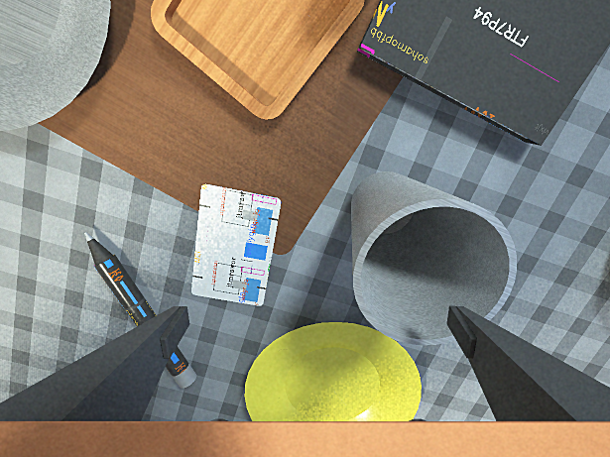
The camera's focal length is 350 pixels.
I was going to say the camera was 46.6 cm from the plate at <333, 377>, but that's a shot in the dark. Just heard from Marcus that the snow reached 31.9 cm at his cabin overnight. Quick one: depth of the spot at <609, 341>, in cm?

27.5

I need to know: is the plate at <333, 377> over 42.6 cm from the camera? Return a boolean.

false

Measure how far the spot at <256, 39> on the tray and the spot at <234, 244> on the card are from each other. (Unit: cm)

13.1

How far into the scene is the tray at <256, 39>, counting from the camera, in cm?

20.6

